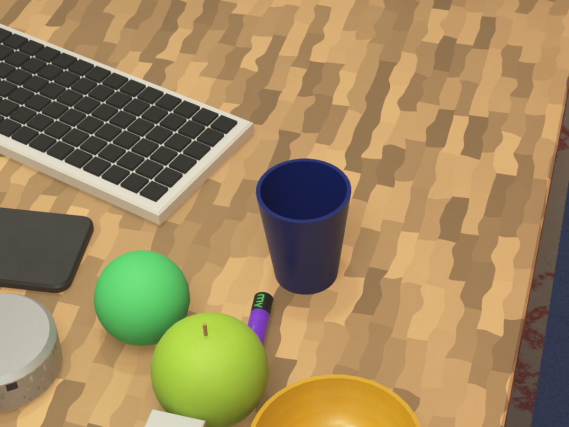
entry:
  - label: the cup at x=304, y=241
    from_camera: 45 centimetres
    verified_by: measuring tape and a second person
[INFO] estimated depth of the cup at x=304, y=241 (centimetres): 45
